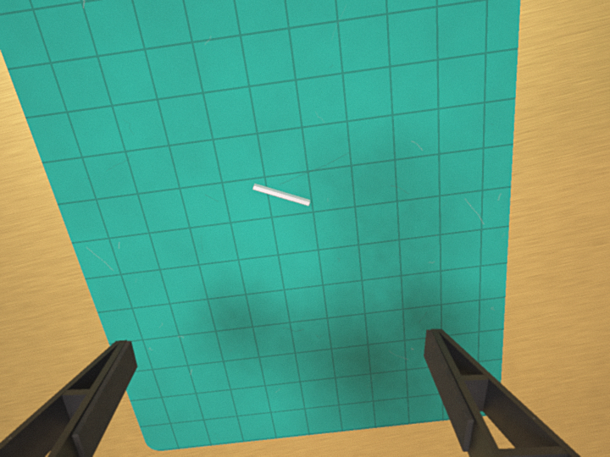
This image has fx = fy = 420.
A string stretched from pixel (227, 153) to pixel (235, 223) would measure 4.5cm.
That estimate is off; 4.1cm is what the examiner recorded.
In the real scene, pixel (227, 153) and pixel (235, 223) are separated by 4.1cm, point to point.
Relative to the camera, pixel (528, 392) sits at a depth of 29.3cm.
